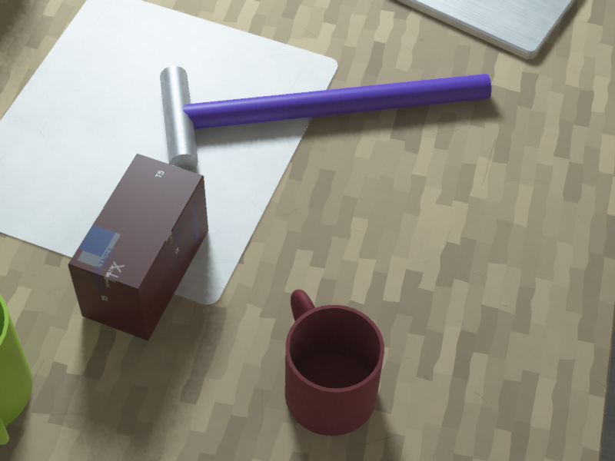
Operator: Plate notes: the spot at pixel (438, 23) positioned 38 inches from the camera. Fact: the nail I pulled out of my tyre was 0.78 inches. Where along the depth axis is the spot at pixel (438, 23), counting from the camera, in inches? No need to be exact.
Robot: 38 inches
